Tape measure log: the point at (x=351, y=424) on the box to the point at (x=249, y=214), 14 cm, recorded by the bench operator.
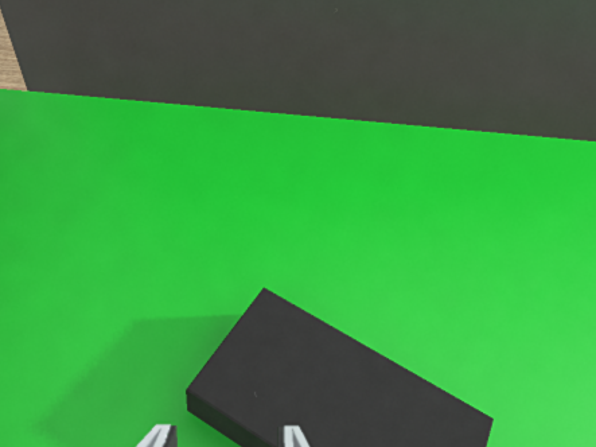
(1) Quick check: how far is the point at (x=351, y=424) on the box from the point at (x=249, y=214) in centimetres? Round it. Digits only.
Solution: 14
